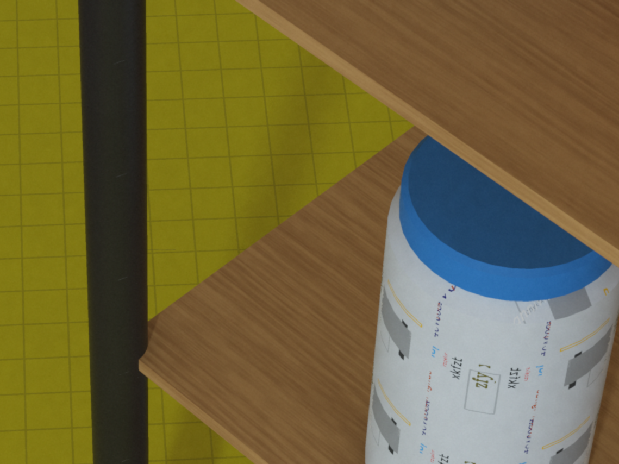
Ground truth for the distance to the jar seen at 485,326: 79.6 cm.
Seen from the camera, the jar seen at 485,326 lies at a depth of 79.6 cm.
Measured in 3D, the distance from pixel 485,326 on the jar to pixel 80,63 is 16 cm.
